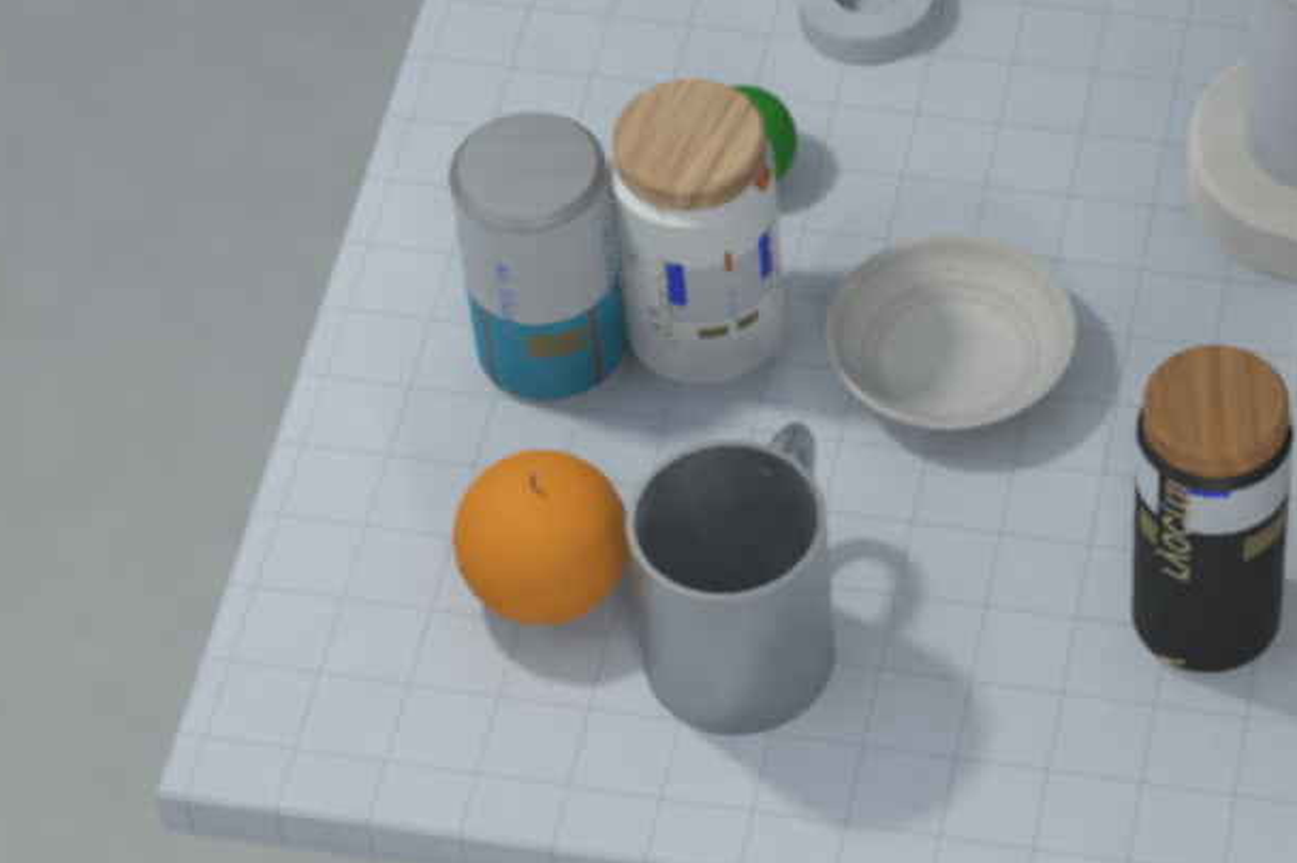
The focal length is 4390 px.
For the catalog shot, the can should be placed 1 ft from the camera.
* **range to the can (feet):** 6
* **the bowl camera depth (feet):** 6
